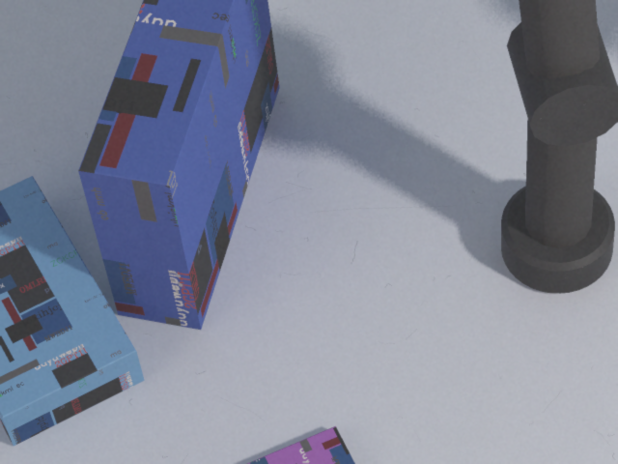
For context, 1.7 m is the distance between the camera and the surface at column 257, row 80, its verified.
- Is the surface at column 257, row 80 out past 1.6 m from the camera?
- yes
